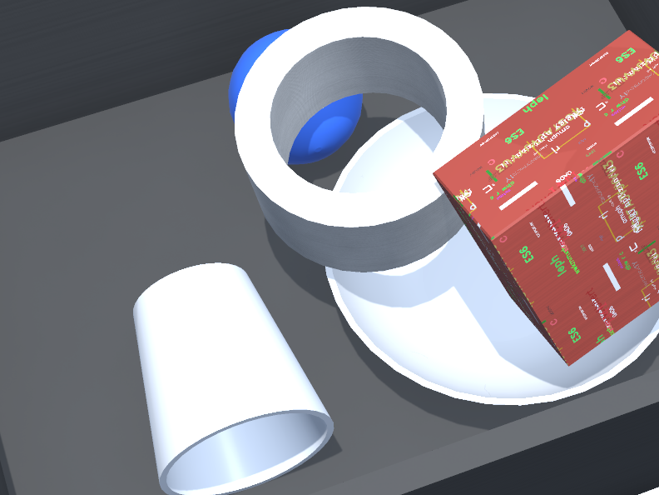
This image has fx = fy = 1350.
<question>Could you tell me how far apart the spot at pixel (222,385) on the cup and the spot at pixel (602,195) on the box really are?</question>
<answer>Approx. 6.7 inches</answer>
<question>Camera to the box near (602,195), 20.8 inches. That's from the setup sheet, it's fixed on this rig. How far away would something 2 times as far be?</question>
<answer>41.6 inches</answer>
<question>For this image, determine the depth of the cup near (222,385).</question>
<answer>Approx. 22.2 inches</answer>
